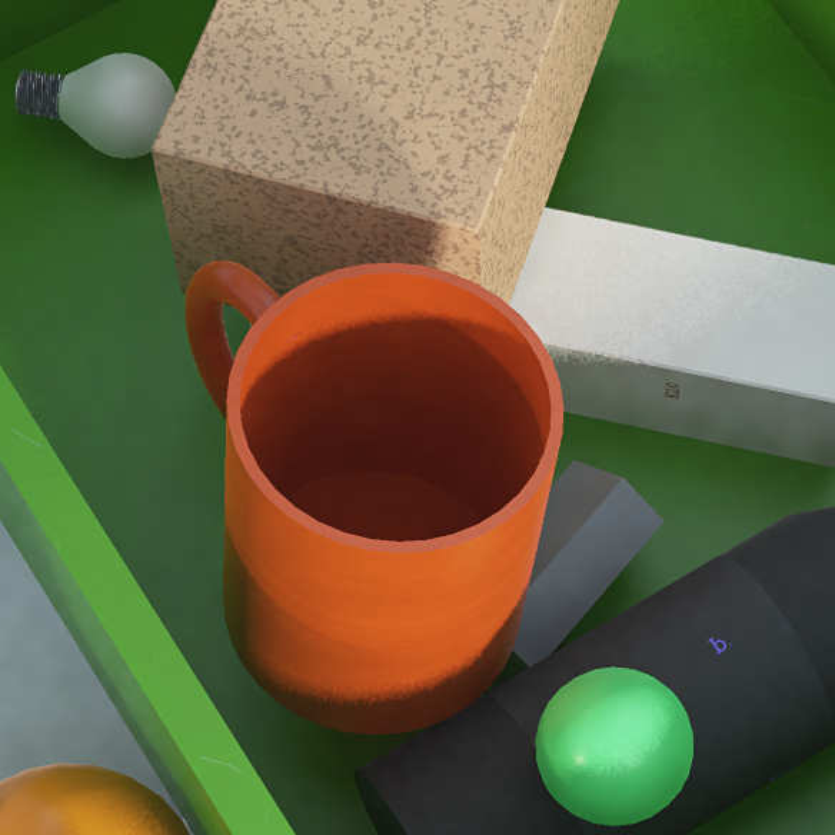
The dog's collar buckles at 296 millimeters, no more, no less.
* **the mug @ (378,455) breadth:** 79 millimeters
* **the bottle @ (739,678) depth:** 765 millimeters
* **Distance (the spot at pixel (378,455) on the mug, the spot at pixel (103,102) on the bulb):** 156 millimeters
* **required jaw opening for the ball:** 39 millimeters
